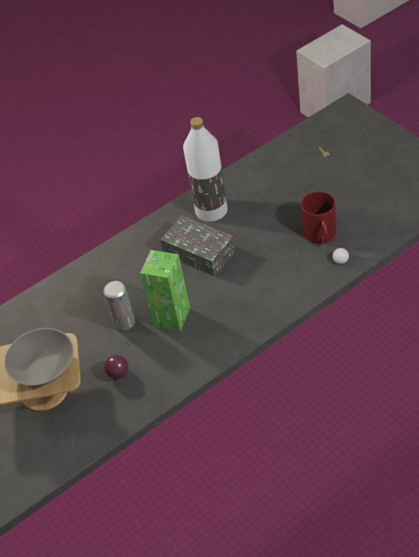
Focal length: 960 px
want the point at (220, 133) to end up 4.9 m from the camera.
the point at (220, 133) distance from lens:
4.1 m
